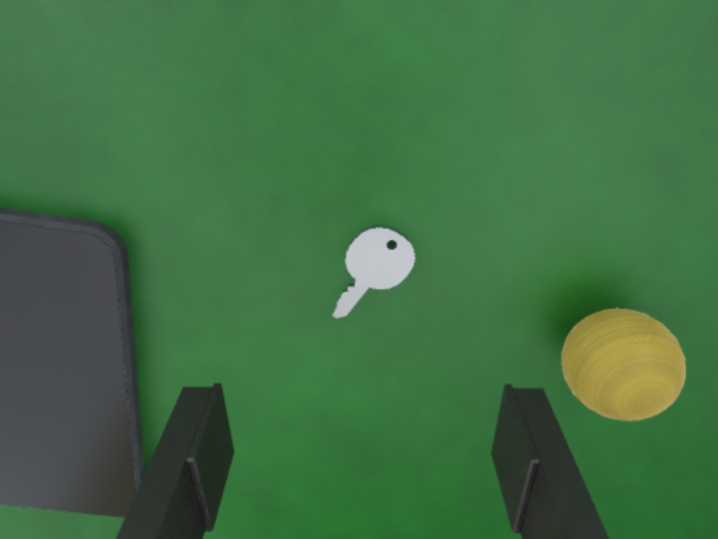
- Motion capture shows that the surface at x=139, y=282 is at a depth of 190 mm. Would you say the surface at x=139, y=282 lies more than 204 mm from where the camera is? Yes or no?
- no
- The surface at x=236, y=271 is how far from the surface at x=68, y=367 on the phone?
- about 82 mm
